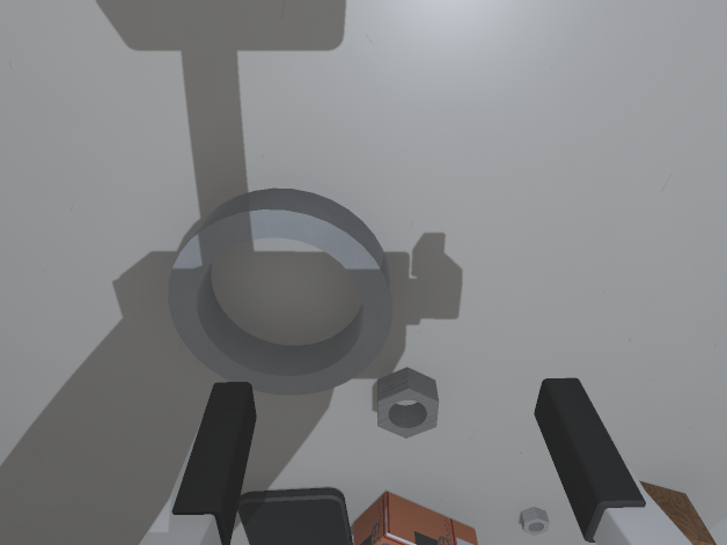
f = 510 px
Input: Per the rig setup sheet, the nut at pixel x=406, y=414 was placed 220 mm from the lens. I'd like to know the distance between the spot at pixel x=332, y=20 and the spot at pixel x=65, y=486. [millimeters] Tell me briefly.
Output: I get 255 mm.
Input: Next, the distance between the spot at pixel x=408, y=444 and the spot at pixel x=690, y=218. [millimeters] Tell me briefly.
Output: It comes to 150 mm.
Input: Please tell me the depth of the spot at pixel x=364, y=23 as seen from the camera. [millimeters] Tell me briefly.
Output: The camera is 148 mm from the spot at pixel x=364, y=23.
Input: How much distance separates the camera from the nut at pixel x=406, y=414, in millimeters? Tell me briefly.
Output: 220 mm.
